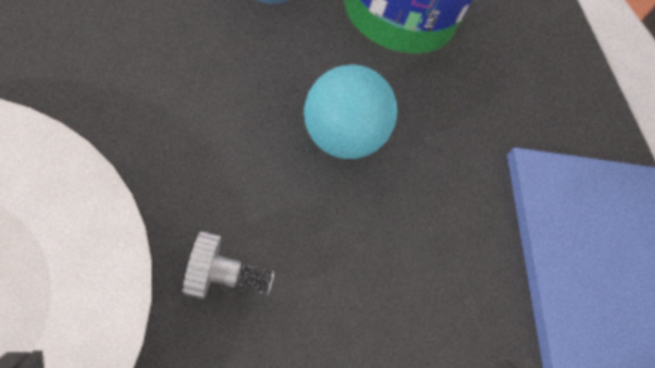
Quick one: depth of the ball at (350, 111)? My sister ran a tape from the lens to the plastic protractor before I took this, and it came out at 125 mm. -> 222 mm or so.
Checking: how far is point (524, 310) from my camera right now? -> Approximately 232 mm.
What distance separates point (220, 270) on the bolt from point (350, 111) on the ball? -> 81 mm
